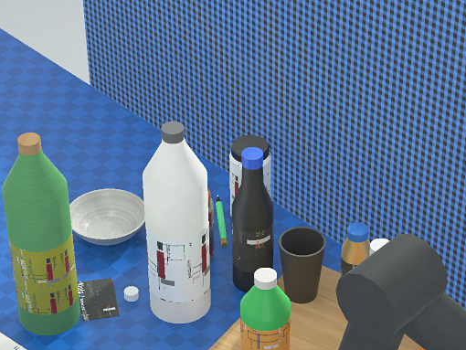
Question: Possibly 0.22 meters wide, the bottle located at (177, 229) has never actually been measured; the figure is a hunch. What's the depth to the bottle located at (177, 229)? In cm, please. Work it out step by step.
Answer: Physical size ~ 8.5 cm
Opposite edges: (146, 223), (208, 221)
Size in the image = sqrt((208 - 146)**2 + (223 - 221)**2) = 62 px
Focal length ~ 1540 px
Depth = focal length * physical size / size in the image = 1540 * 8.5 / 62 = 211.1 cm
